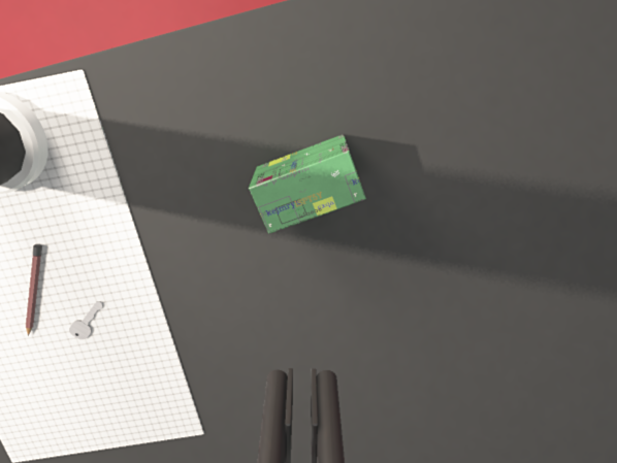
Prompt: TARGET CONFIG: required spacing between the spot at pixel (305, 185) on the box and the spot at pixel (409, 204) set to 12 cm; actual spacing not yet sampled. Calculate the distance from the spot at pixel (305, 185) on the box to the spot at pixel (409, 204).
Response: ~12.7 cm

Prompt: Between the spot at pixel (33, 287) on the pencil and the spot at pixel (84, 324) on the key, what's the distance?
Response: ~6.1 cm

